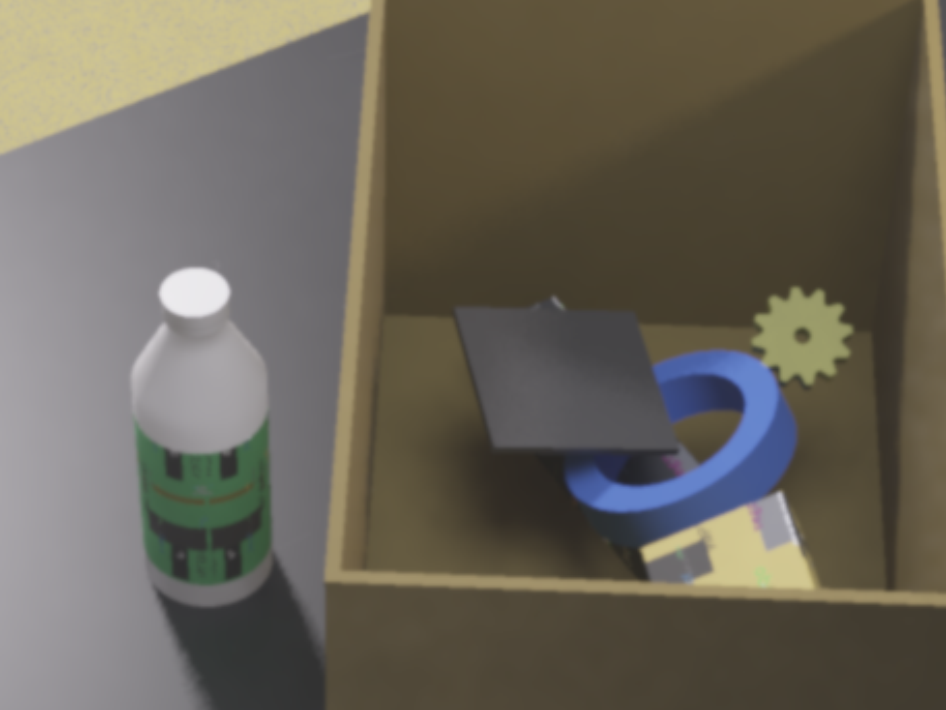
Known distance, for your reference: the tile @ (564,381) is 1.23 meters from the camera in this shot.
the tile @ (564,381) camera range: 1.23 meters
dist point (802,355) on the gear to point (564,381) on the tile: 0.08 meters
